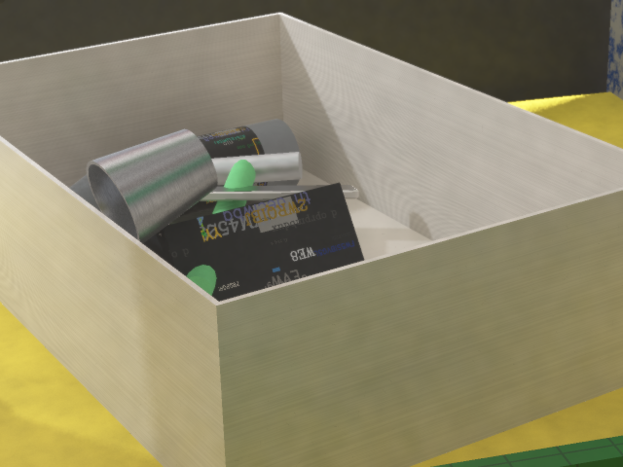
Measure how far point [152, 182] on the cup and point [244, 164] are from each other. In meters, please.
0.286 m.
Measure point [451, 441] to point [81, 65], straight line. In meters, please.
0.613 m.
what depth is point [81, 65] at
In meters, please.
1.456 m.
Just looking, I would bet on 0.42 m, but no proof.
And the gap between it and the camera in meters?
1.456 m.
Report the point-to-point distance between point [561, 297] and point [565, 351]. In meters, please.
0.048 m.
